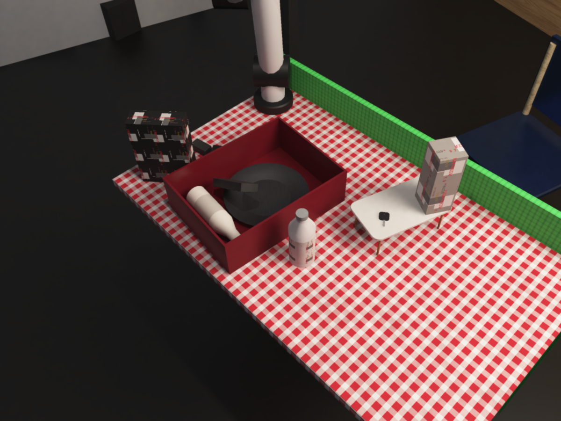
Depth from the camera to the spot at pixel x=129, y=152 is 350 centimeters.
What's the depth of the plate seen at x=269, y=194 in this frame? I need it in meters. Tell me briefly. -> 1.78 m from the camera.
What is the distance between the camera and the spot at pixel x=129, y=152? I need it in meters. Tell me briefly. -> It's 3.5 m away.
